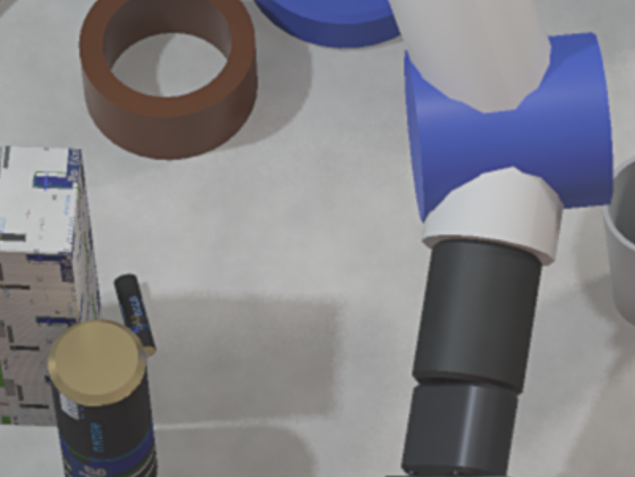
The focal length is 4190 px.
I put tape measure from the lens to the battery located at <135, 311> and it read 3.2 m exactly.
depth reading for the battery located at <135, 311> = 3.2 m
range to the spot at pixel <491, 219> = 3 m
